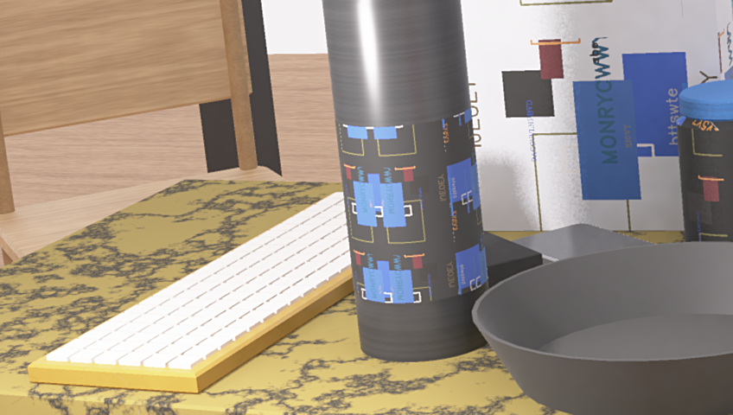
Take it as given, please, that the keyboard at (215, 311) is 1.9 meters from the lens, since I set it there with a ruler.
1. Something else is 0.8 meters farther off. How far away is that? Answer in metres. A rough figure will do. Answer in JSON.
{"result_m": 2.7}
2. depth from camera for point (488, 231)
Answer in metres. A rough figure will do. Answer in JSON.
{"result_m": 2.1}
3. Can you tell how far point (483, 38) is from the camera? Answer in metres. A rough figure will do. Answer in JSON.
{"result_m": 2.1}
